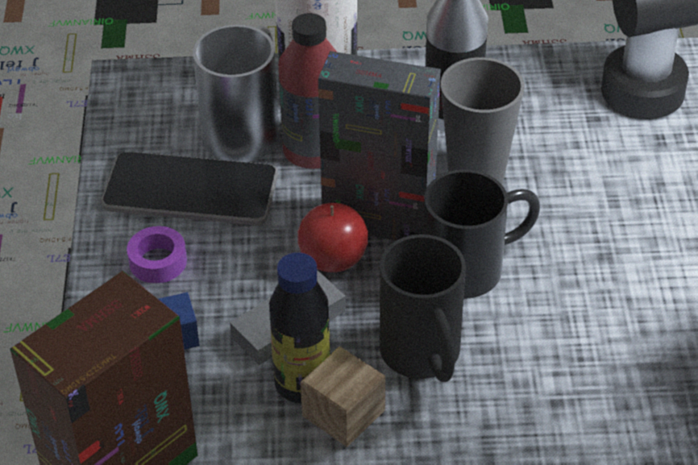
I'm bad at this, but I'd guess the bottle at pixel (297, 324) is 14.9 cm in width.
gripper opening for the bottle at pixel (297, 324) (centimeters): 4.5
